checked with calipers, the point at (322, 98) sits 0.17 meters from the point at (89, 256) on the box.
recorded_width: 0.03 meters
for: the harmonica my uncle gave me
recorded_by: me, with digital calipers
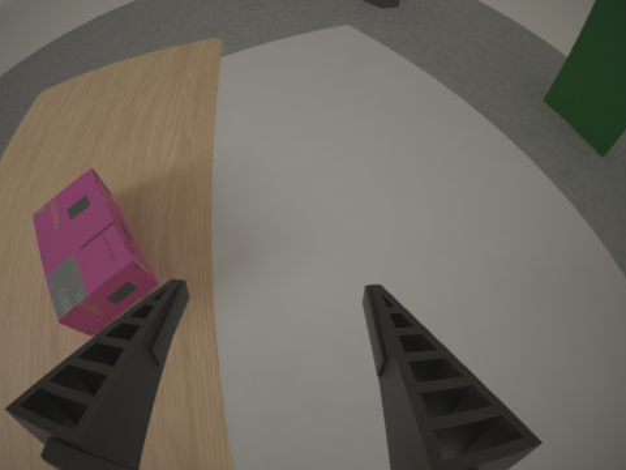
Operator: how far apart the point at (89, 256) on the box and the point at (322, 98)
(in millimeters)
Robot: It comes to 170mm.
